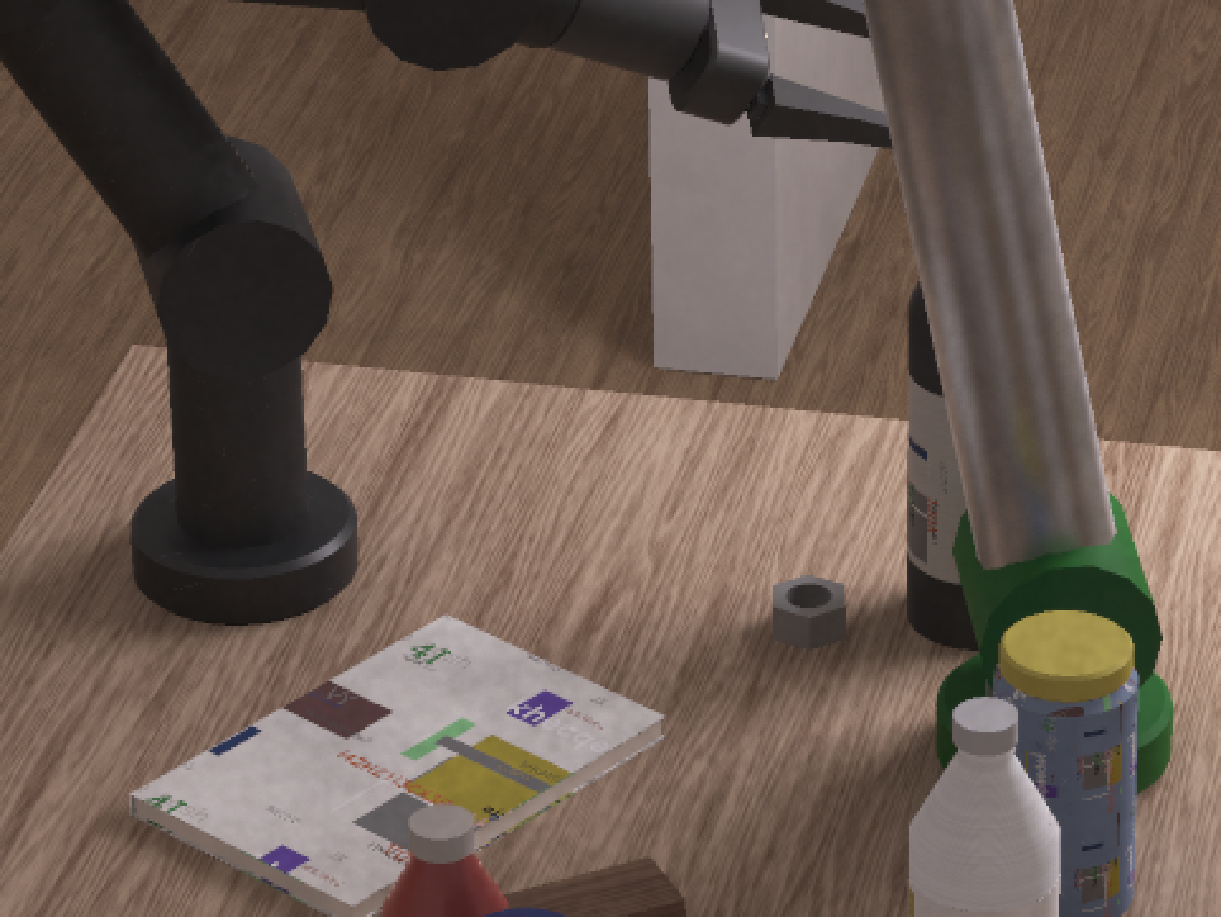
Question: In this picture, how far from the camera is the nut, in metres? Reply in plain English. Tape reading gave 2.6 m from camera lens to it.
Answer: No need to estimate: it's 2.6 m.

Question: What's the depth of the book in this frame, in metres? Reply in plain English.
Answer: 2.52 m from the camera.

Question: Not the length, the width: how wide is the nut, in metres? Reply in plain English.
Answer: 0.03 m

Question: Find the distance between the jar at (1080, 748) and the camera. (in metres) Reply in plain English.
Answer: 2.37 m from the camera.

